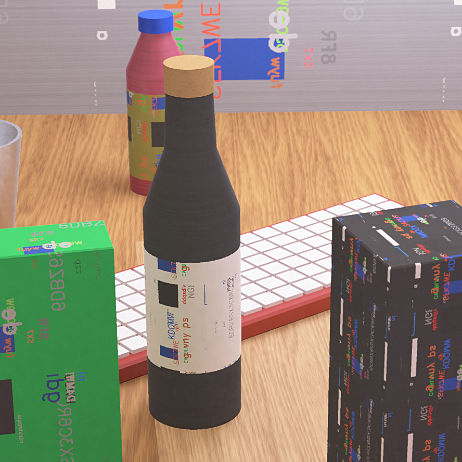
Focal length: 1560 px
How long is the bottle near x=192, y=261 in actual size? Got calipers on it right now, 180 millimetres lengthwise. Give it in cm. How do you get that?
Actual size = 18.0 cm, as given
There's nothing to calculate: the length is 18.0 cm.
